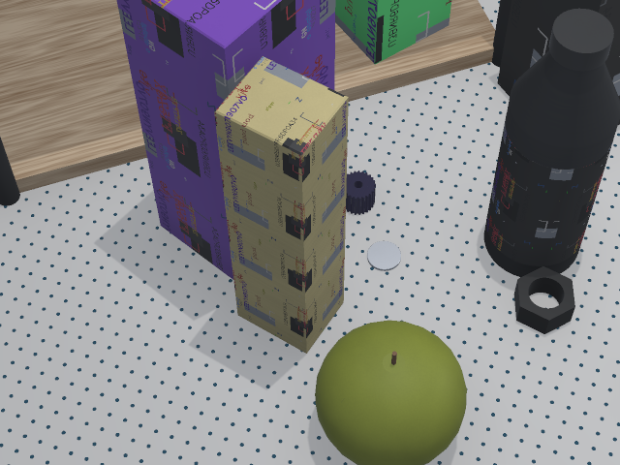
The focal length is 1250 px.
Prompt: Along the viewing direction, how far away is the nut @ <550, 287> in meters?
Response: 0.745 meters

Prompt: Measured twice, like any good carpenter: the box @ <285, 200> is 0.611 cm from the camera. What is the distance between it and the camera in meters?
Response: Roughly 0.611 meters. The 0.611 cm figure must have the wrong number or unit.

